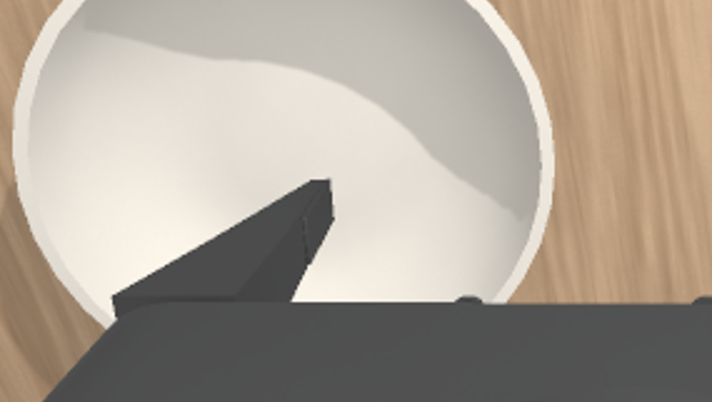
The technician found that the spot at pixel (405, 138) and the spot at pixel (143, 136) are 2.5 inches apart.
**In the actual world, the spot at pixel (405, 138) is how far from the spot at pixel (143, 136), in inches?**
2.5 inches

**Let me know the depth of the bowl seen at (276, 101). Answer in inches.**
7.2 inches.

